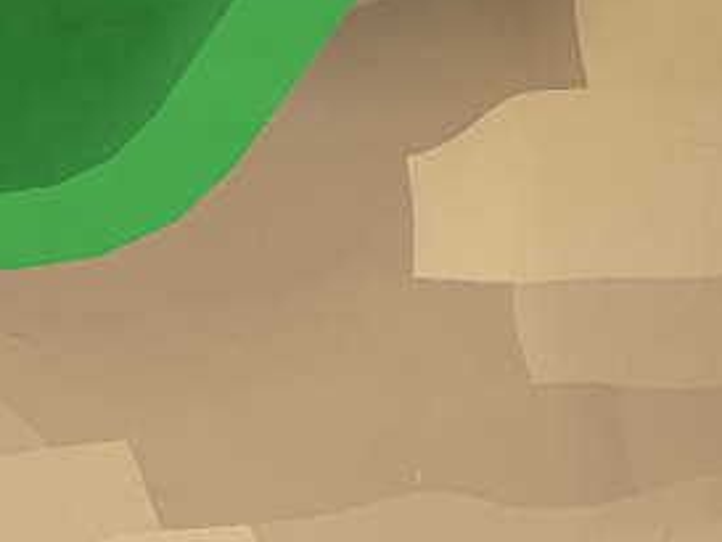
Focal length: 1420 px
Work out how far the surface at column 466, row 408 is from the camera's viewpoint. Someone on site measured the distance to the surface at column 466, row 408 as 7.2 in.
7.2 in
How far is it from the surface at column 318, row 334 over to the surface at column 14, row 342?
1.4 in
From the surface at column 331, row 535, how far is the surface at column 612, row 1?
3.4 in
